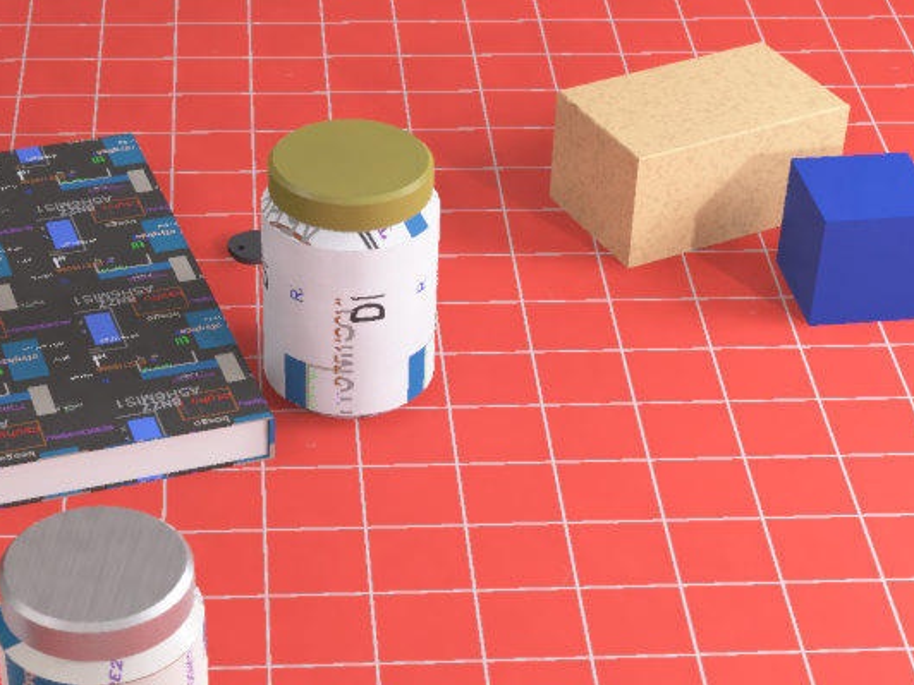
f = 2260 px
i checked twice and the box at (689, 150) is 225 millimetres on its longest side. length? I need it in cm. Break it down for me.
Actual size = 22.5 cm (given)
No estimate is needed, so the answer is 22.5 cm.
